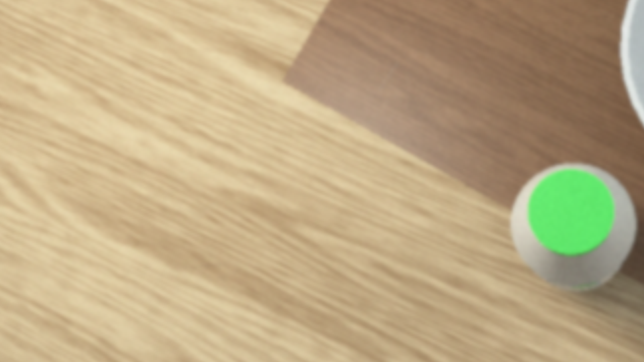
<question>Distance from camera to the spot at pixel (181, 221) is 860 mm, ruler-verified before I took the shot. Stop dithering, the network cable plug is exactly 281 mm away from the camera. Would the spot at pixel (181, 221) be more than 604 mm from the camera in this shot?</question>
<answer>Yes</answer>
